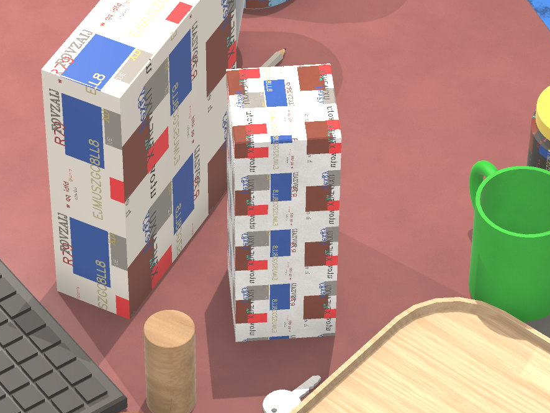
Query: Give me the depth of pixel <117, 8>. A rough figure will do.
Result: 187 centimeters.
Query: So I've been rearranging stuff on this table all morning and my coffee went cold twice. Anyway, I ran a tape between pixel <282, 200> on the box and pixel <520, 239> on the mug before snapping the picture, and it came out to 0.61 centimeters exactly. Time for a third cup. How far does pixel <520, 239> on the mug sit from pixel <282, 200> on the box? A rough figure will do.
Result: 0.61 centimeters can't be right. It looks like about 17 centimeters.
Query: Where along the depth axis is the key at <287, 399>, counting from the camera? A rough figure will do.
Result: 190 centimeters.
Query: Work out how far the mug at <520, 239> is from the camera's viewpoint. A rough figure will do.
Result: 190 centimeters.
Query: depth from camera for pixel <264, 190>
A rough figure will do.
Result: 184 centimeters.
